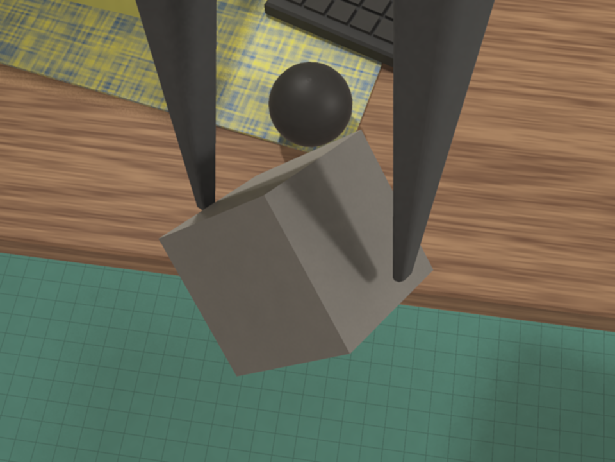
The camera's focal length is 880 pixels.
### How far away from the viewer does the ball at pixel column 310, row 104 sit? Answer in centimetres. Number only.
56.5

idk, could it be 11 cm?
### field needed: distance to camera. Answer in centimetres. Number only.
56.5

